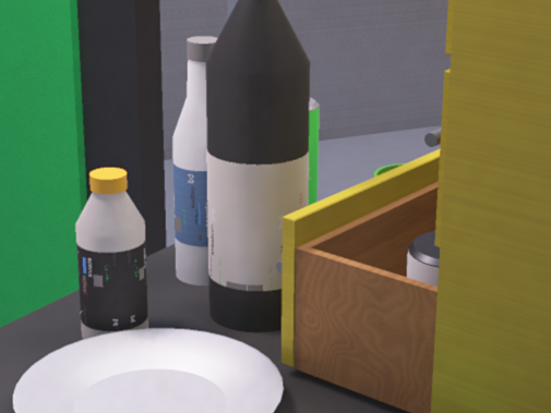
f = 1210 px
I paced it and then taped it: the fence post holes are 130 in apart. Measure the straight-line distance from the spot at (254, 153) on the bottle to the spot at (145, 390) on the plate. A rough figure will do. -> 8 in.
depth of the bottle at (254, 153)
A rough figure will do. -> 40 in.
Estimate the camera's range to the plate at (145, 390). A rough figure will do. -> 38 in.
